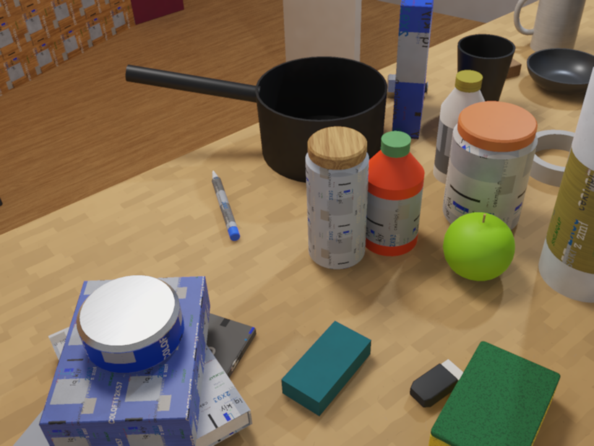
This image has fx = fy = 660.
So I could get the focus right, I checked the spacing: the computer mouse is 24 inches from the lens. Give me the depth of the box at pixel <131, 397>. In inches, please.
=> Approximately 20.4 inches.
